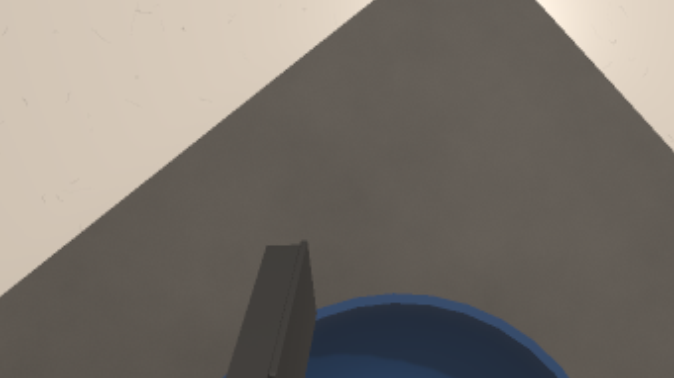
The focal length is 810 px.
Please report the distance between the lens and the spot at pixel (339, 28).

0.322 m

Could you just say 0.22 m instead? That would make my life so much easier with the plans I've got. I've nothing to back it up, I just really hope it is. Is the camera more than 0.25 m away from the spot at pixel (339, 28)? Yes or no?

yes

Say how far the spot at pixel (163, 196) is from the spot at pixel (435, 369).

0.119 m

